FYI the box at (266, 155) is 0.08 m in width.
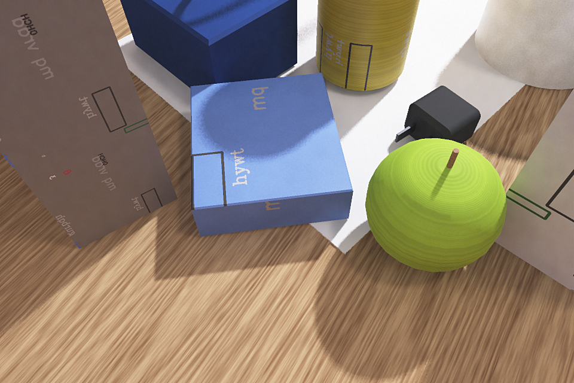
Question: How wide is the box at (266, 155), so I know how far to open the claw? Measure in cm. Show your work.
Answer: Real size ≈ 8.0 cm (from the question)
No estimate is needed, so the answer is 8.0 cm.
